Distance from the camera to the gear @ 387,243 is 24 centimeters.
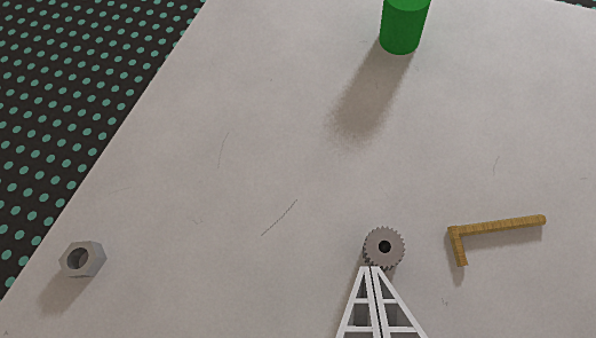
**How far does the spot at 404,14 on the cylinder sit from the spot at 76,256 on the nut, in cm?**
31.2 centimeters

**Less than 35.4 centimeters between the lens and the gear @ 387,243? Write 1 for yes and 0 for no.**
1

